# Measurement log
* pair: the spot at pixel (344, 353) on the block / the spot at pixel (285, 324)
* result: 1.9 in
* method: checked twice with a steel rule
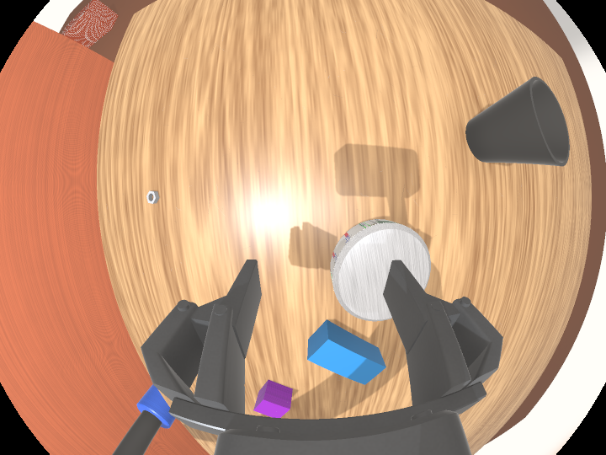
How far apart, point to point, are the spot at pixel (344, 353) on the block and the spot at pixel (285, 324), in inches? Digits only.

1.9

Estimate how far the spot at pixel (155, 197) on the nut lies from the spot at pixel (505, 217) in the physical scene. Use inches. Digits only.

11.3

